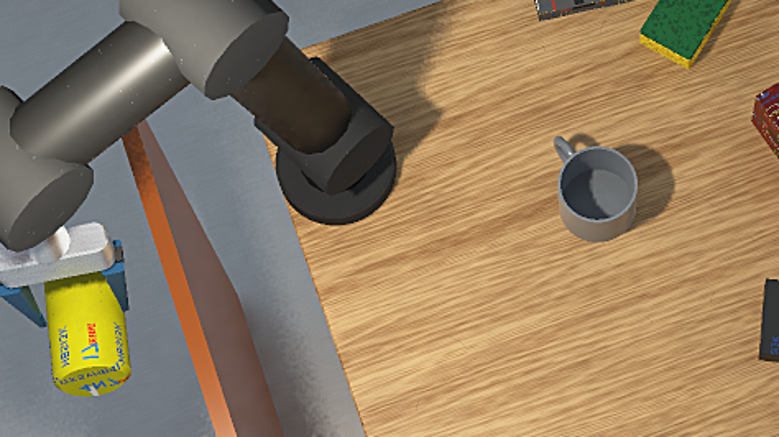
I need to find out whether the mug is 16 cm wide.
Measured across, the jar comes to 7 cm.
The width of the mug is 9 cm.
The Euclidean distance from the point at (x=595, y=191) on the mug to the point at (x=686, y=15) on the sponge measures 23 cm.
